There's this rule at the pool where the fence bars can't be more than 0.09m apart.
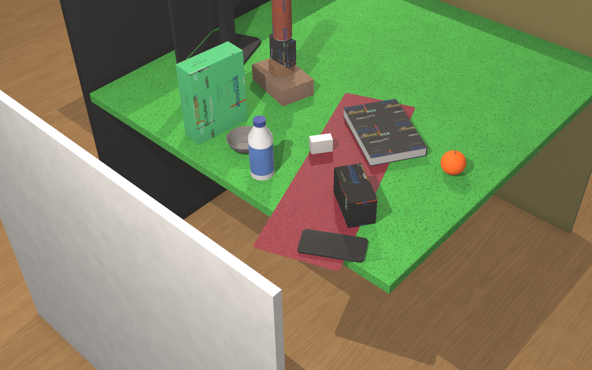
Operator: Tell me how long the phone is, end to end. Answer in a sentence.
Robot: Along its longest axis, the phone measures 0.15m.
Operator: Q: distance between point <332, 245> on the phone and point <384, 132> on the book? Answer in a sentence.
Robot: Measured point to point, point <332, 245> on the phone and point <384, 132> on the book are 0.41m apart.
